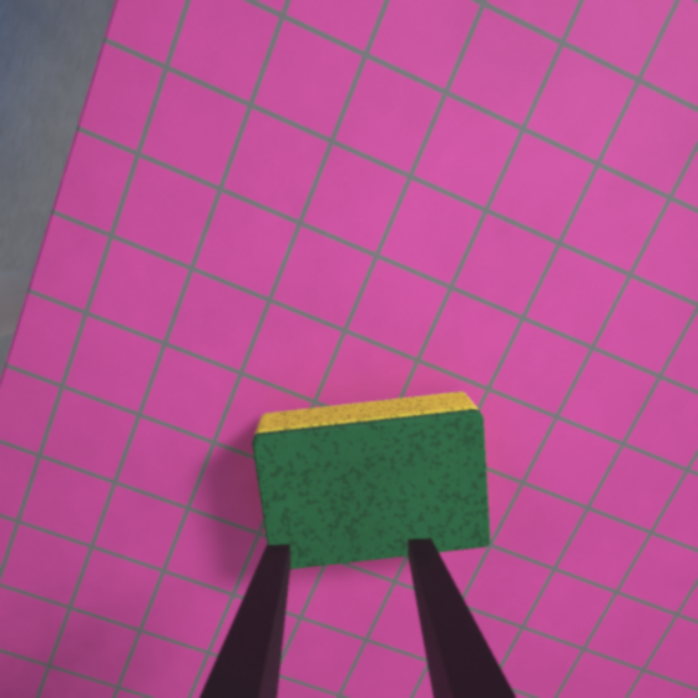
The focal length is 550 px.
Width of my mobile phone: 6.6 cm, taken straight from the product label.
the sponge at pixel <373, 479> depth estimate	22.6 cm
